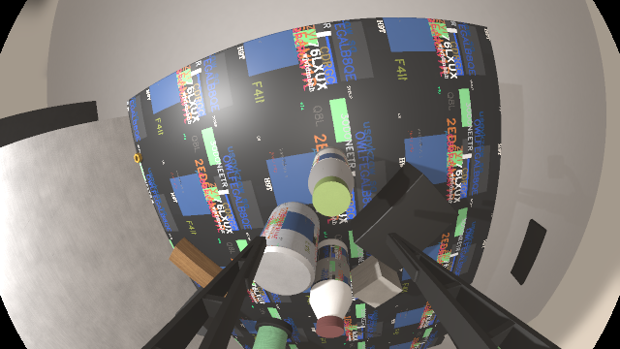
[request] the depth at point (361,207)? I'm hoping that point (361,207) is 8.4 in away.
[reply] roughly 11.2 in
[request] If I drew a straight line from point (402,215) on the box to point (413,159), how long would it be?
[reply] roughly 3.3 in
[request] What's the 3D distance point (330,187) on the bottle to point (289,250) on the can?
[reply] roughly 3.1 in
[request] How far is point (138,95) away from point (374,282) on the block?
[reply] roughly 19.5 in
